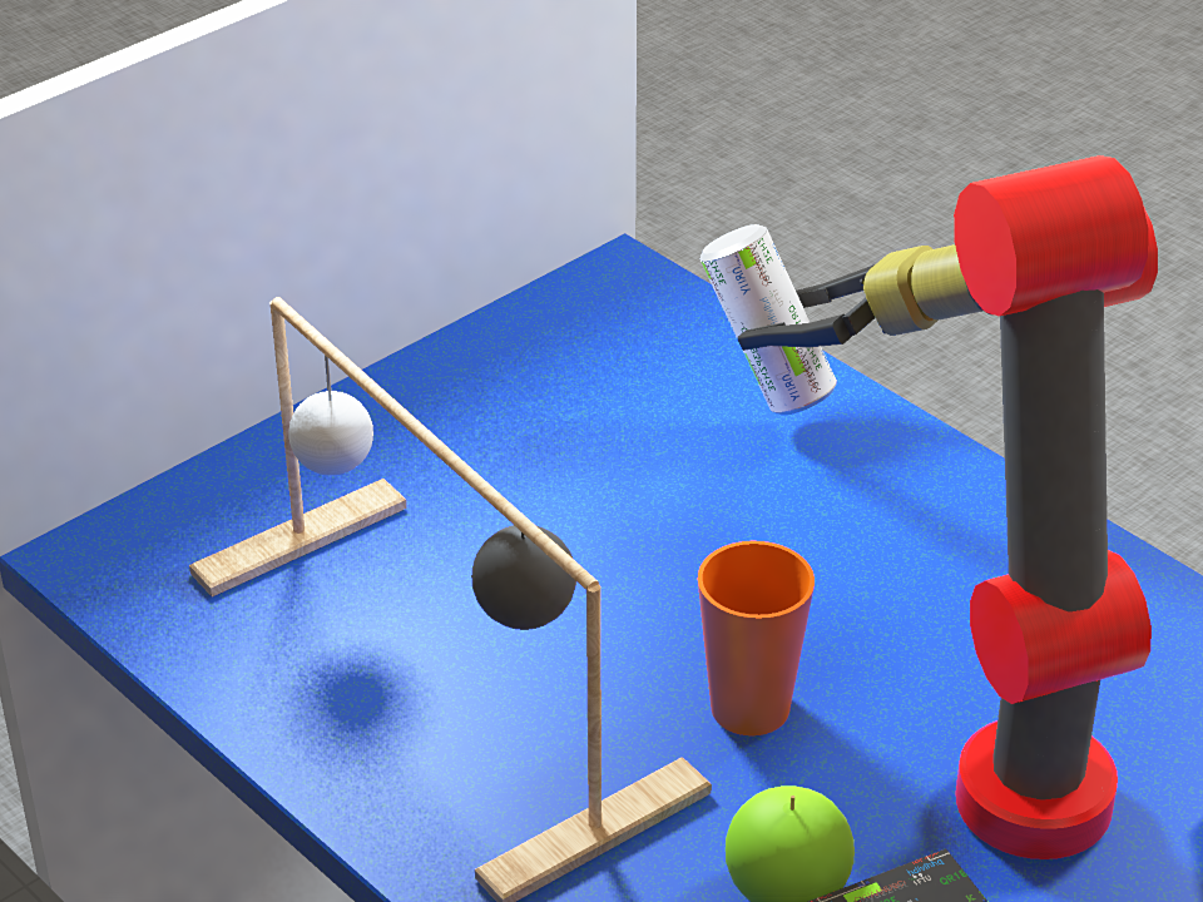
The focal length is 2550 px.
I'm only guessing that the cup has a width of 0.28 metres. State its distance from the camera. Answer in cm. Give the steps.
Actual size ≈ 6.2 cm
Endpoints: (704, 638), (803, 638)
Size in pixels = 803 − 704 = 99 px
Distance from the camera = focal length × actual size ÷ size in pixels = 2550 × 6.2 ÷ 99 = 159.7 cm
